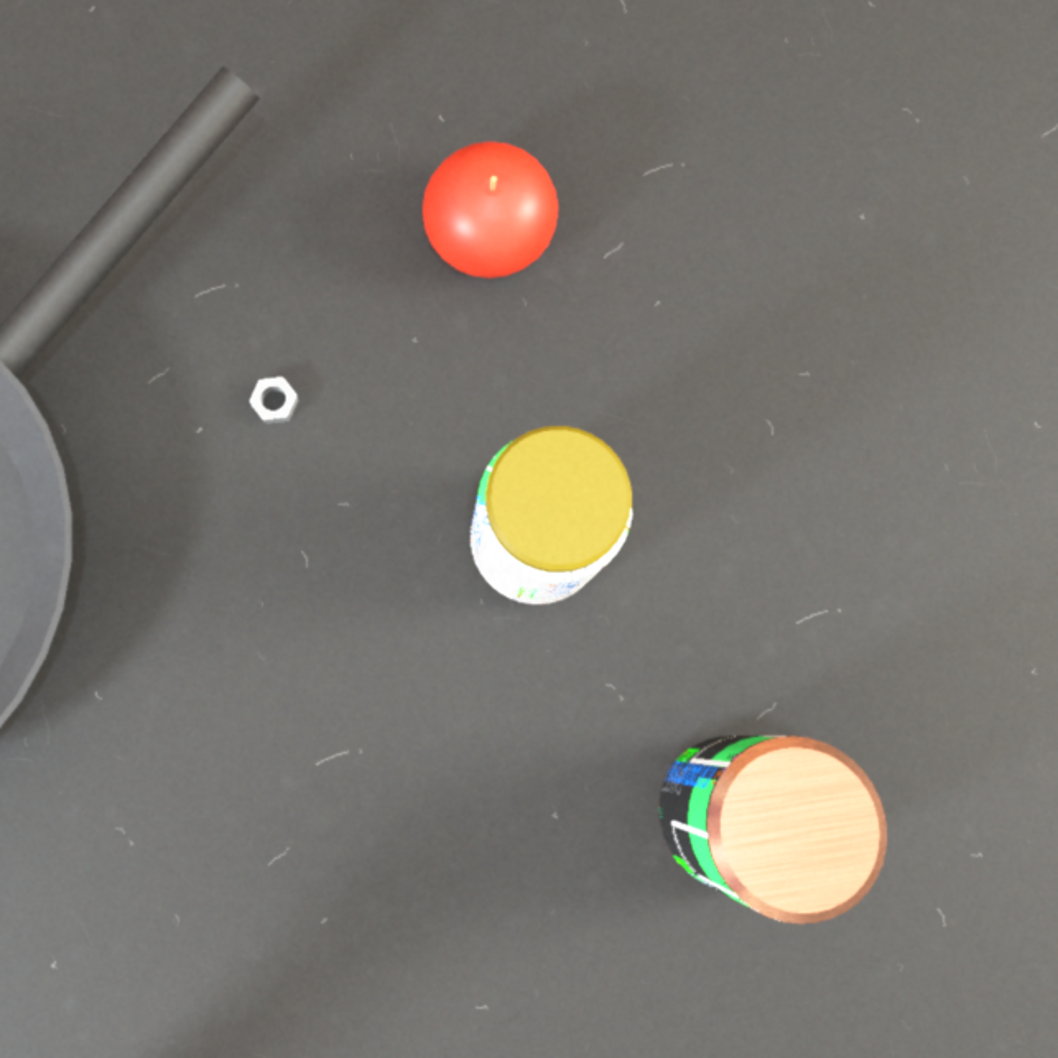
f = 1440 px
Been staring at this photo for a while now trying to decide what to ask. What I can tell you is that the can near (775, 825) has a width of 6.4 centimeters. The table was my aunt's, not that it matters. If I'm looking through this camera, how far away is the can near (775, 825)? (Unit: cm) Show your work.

True size = 6.4 cm (your figure)
Edges: (773, 736), (773, 917)
Size in pixels = 917 - 736 = 181 px
Distance from the camera = focal length * true size / size in pixels = 1440 * 6.4 / 181 = 50.9 cm
